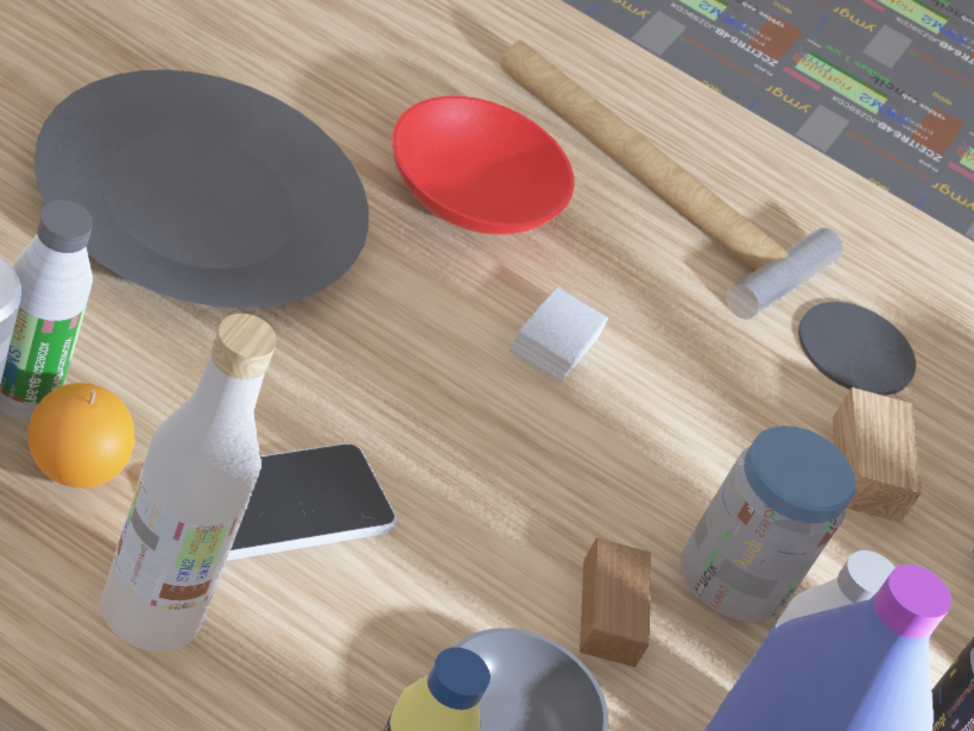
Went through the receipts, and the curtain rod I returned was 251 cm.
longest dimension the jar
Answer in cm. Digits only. 12
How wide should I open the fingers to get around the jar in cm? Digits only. 7
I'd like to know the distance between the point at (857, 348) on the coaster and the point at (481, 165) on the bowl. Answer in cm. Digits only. 29
